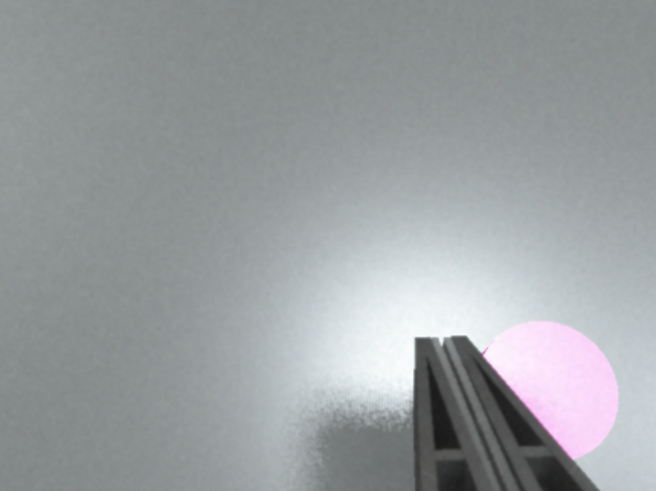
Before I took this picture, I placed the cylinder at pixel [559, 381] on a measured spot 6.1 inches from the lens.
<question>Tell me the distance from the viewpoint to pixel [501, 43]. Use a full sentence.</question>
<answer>Relative to the camera, pixel [501, 43] sits at a depth of 8.6 inches.</answer>
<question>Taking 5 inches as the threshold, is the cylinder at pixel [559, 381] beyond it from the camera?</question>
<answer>yes</answer>
